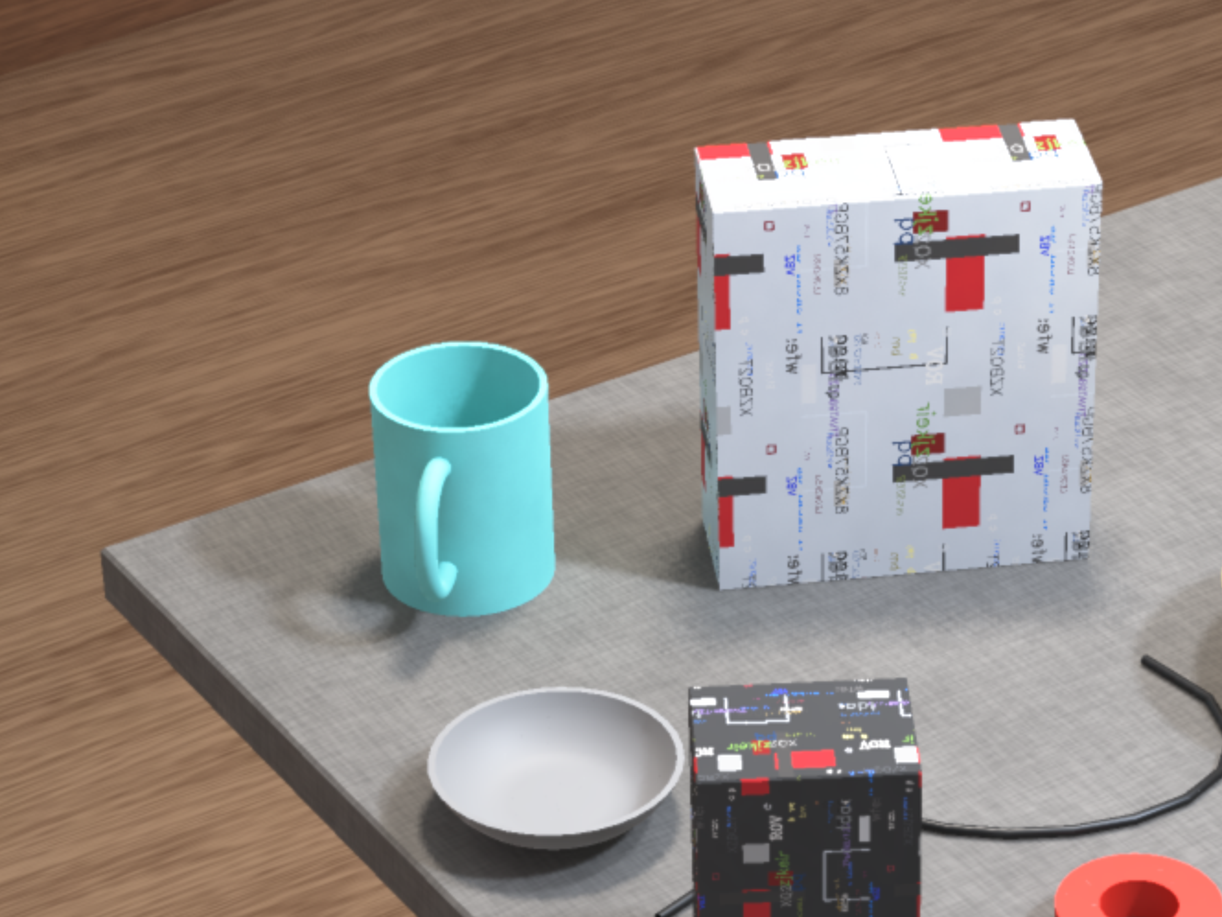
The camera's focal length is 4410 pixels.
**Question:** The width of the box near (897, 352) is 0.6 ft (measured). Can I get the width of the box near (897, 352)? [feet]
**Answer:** 0.6

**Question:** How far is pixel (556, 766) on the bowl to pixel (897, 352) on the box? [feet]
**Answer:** 0.8

